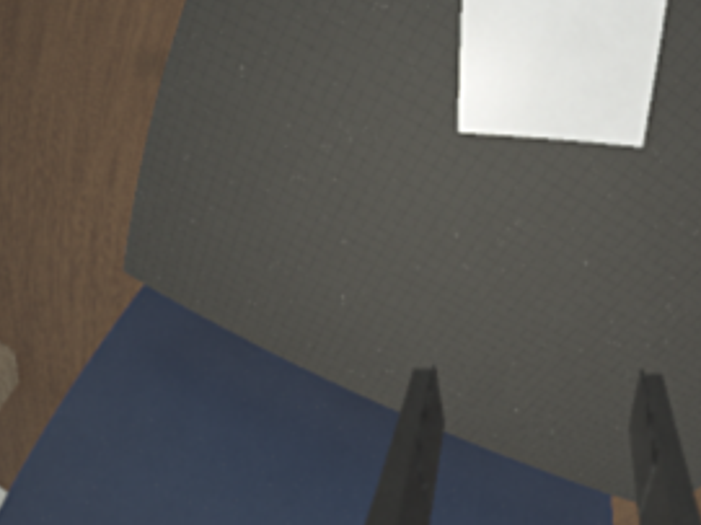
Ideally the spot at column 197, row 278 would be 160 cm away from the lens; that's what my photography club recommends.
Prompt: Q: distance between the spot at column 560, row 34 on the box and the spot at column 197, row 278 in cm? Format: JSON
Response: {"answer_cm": 39}

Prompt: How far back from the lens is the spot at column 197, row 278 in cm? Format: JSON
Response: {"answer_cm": 55.7}

